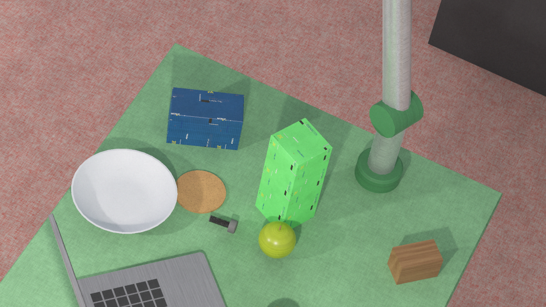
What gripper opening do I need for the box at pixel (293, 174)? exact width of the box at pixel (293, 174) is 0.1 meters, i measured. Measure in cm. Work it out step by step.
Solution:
True span ≈ 10.0 cm (from the question)
So the width is 10.0 cm.
